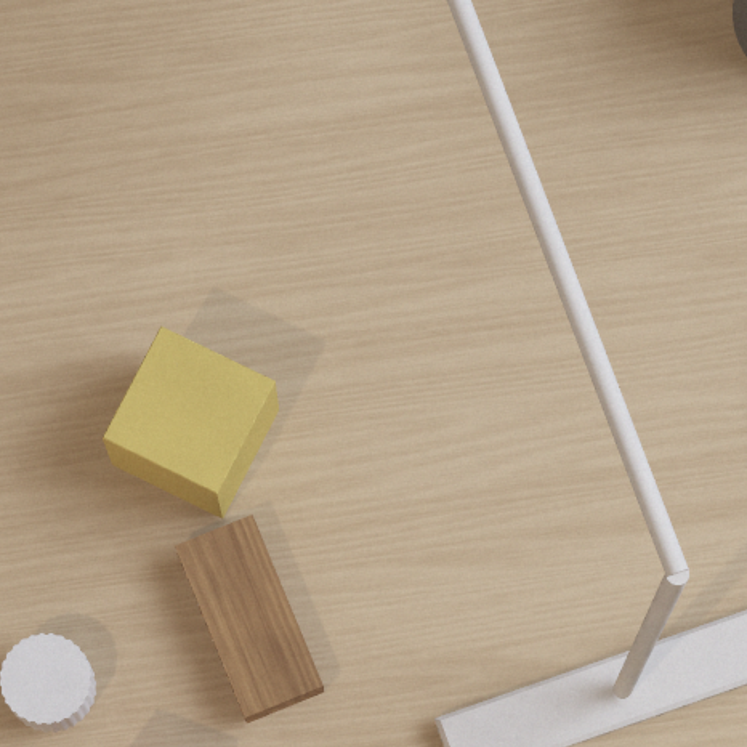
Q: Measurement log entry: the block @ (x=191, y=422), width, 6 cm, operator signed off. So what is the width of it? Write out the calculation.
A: Actual size = 6.0 cm (as stated)
No estimate is needed, so the answer is 6.0 cm.
